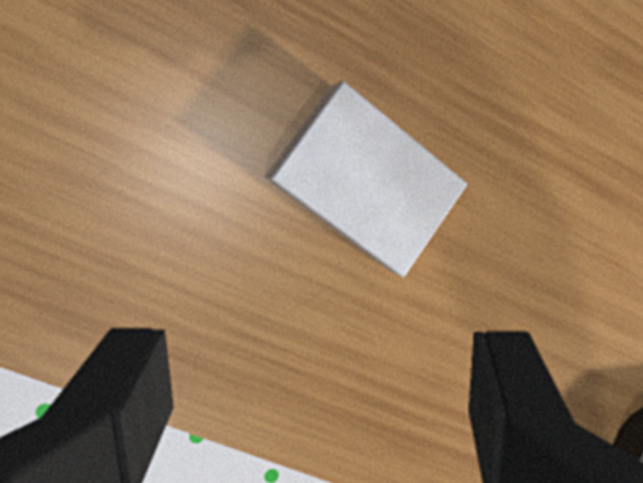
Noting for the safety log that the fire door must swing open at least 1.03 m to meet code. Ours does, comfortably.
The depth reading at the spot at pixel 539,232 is 0.36 m.
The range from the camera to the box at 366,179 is 0.32 m.
